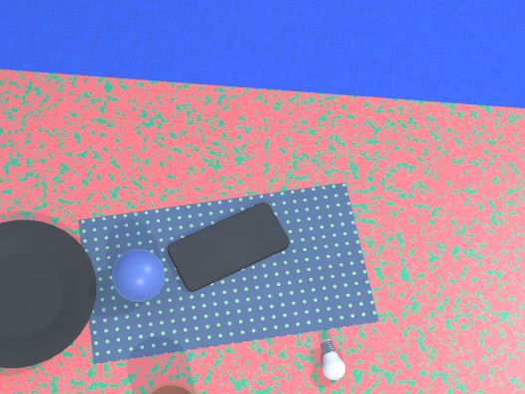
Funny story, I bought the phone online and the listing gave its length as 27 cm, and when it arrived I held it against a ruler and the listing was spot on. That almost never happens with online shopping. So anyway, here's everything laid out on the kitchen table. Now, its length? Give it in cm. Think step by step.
True size ≈ 27.0 cm, as given
Answer: 27.0 cm
